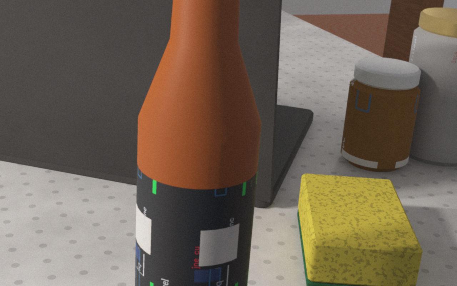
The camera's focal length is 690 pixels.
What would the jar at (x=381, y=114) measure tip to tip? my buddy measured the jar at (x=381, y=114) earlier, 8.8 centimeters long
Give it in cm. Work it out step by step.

Physical span ≈ 8.8 cm (as stated)
Answer: 8.8 cm
